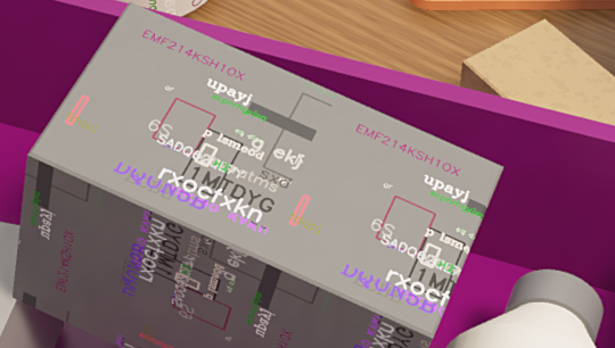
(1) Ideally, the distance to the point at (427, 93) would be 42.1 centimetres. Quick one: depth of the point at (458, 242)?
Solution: Approximately 45.3 centimetres.
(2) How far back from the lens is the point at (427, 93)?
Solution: 53.1 centimetres from the camera.
